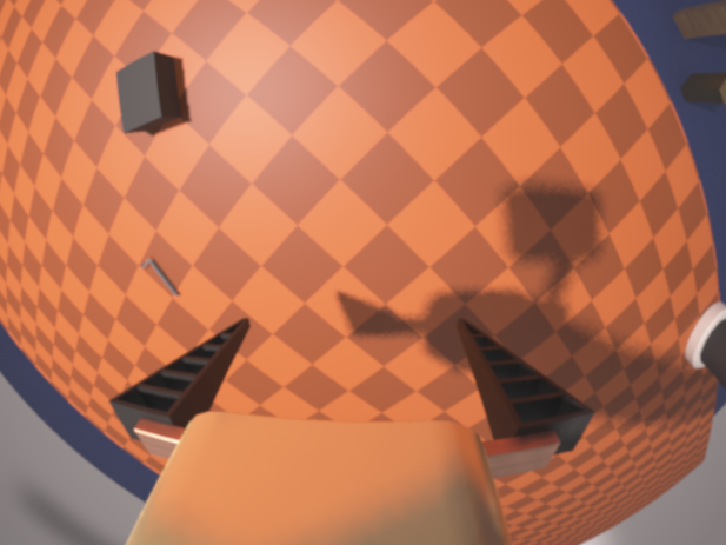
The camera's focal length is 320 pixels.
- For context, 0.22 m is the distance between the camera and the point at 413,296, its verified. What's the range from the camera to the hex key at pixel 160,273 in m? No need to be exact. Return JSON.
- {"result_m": 0.22}
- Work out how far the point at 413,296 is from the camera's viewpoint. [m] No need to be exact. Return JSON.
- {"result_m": 0.22}
